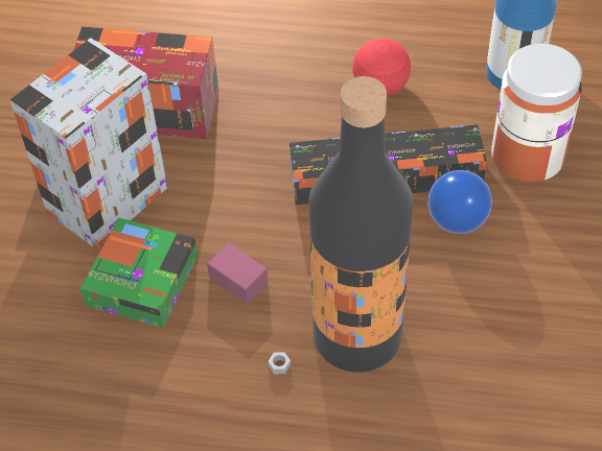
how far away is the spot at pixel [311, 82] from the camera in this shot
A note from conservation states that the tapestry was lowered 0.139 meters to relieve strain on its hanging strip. About 1.199 meters.
